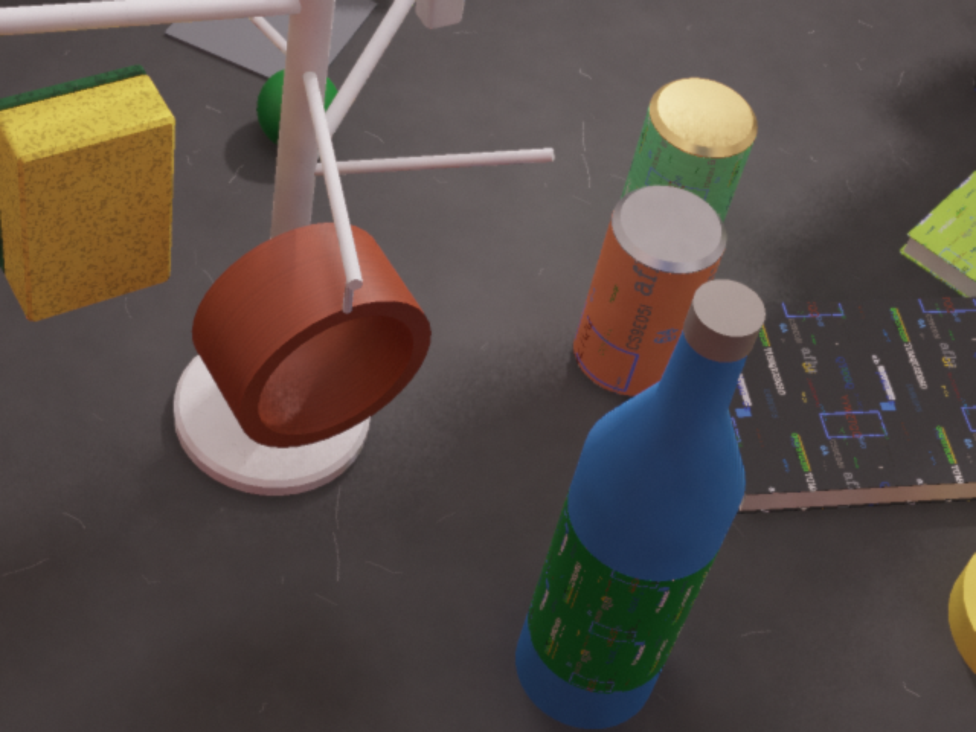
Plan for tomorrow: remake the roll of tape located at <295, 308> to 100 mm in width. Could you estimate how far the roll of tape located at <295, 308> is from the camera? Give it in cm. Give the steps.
Physical span ≈ 9.1 cm
Opposite edges: (221, 392), (397, 275)
Span in pixels = sqrt((397 - 221)^2 + (392 - 275)^2) = 211 px
Focal length ≈ 1780 px
Depth = focal length * physical span / span in pixels = 1780 * 9.1 / 211 = 76.8 cm
